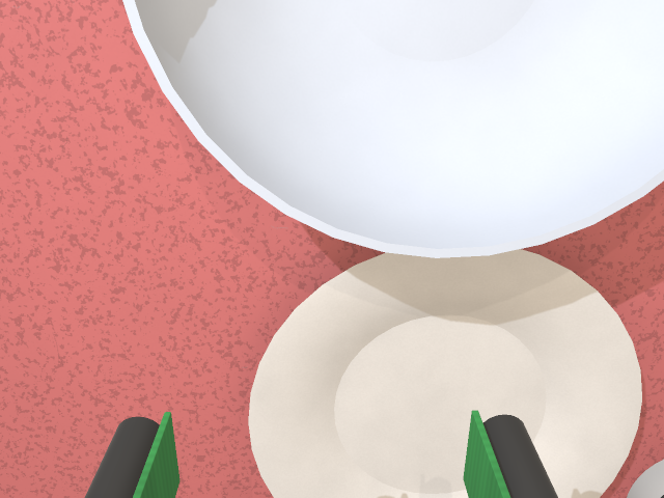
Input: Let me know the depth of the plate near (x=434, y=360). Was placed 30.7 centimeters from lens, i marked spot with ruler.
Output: 30.7 centimeters
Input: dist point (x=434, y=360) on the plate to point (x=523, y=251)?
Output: Approx. 7.6 centimeters
